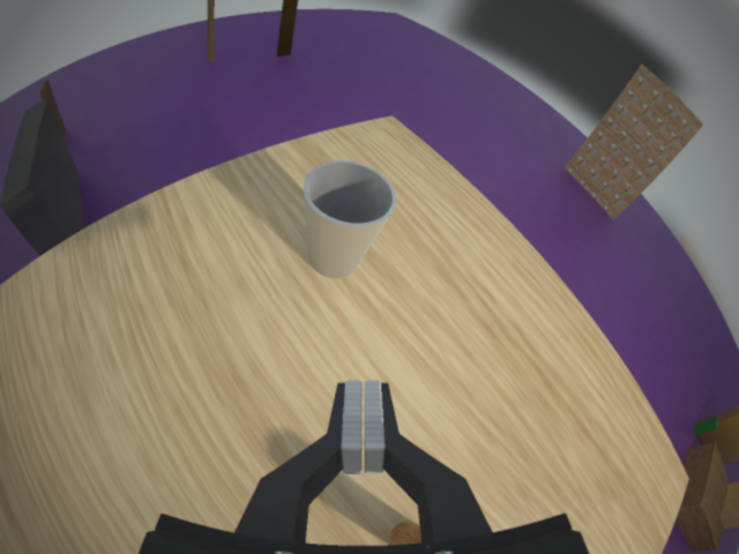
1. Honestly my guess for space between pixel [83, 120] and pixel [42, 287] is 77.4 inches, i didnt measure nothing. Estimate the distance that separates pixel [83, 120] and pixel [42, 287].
92.3 inches.
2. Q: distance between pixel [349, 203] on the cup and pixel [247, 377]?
7.1 inches.
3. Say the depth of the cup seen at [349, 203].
11.4 inches.
